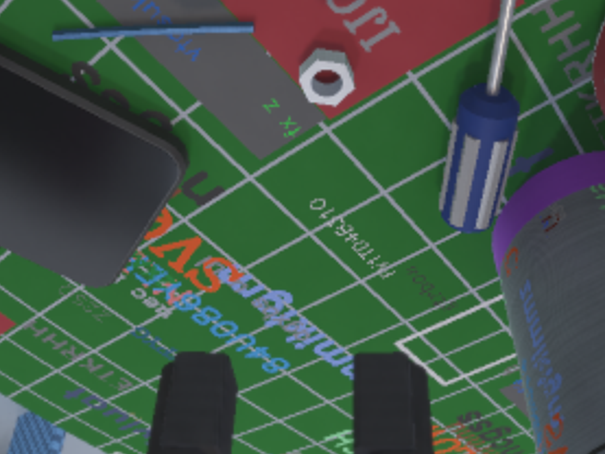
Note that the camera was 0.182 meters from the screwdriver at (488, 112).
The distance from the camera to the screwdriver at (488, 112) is 0.182 meters.
